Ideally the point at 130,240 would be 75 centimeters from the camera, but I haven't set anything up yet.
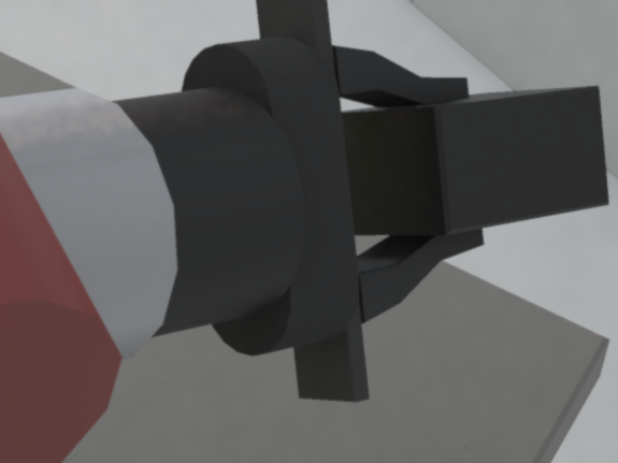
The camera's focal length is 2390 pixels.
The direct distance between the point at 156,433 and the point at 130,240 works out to 27 centimeters.
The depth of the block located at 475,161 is 67 centimeters.
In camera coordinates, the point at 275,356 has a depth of 86 centimeters.
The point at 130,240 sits 58 centimeters from the camera.
